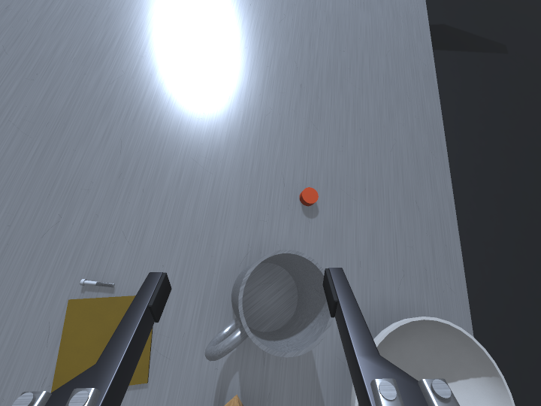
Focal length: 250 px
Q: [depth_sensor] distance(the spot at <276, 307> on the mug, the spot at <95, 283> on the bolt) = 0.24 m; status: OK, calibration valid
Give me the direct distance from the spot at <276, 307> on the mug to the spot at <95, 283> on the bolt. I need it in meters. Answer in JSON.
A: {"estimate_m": 0.24}
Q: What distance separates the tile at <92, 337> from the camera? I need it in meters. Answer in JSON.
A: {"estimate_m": 0.3}
